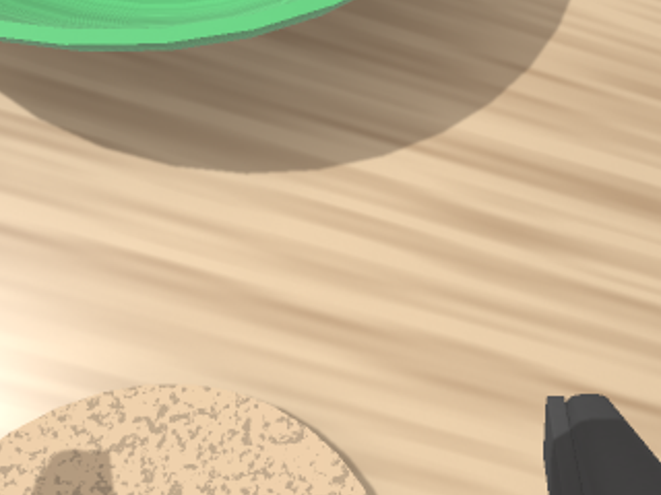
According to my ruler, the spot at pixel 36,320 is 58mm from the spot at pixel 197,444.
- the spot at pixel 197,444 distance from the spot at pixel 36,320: 58mm
